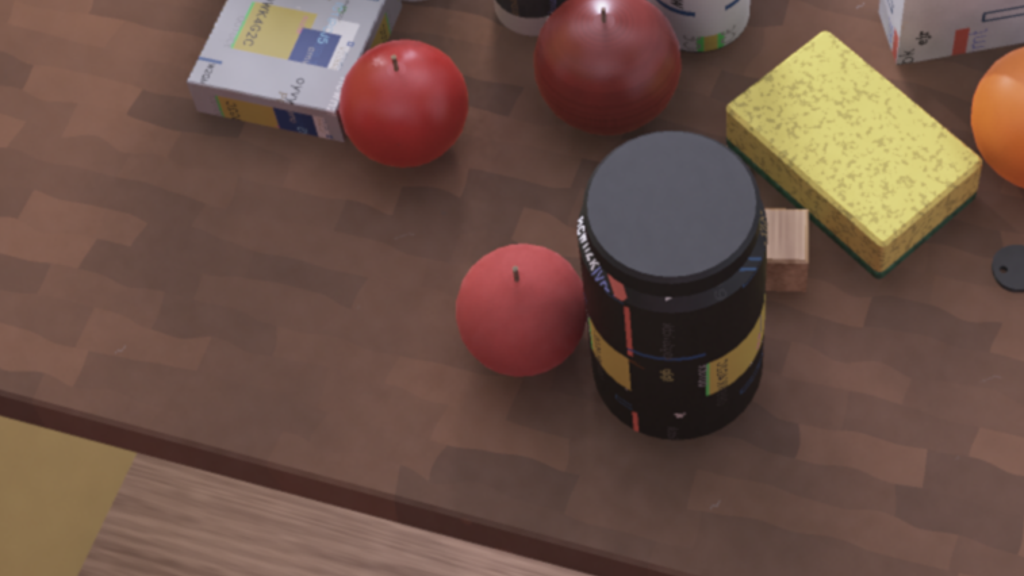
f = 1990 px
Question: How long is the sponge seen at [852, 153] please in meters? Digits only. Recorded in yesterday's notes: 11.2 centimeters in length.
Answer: 0.112

